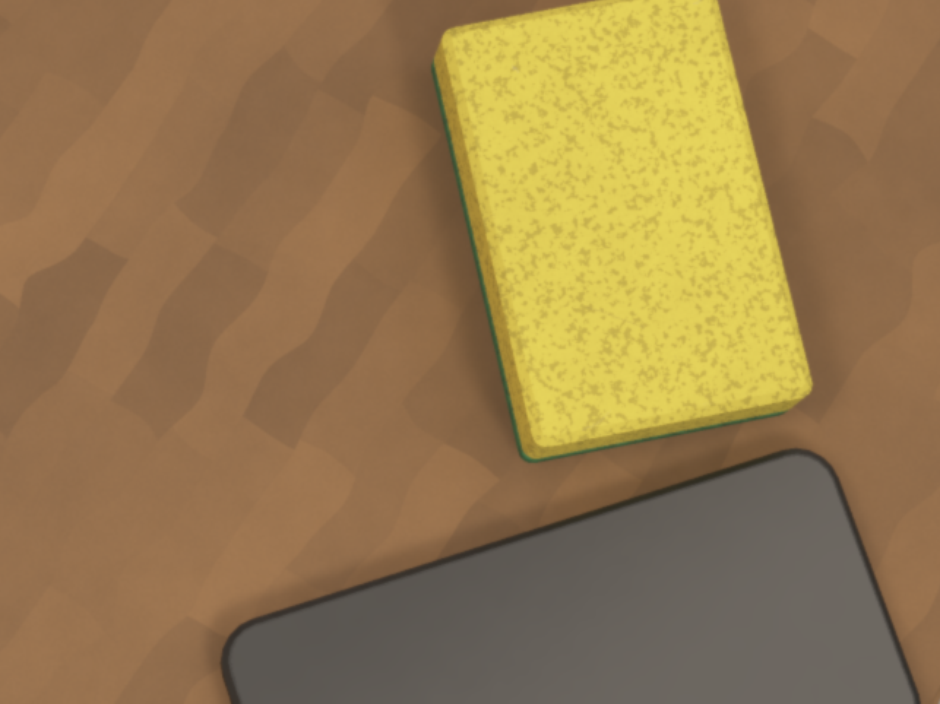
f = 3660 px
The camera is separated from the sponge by 80.4 centimetres.
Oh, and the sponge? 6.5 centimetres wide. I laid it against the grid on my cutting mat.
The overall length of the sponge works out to 9.8 centimetres.
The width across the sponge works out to 6.5 centimetres.
